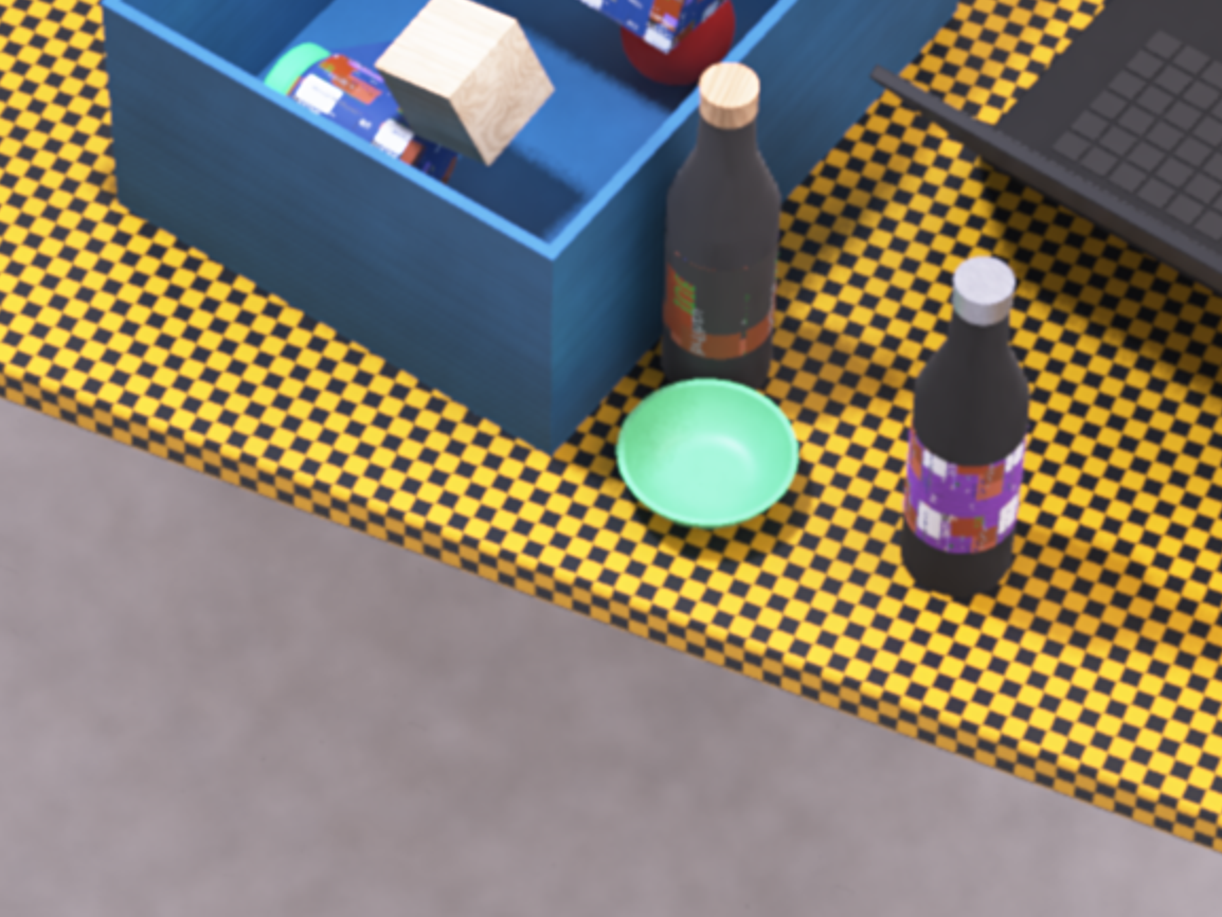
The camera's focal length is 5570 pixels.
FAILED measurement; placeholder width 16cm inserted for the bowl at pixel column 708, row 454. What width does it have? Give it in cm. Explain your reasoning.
Depth: about 298.4 cm
Edge pixels: (619, 453), (797, 453)
Span in the image = 797 - 619 = 178 px
Actual span = depth * span in the image / focal length = 298.4 * 178 / 5570 = 9.5 cm
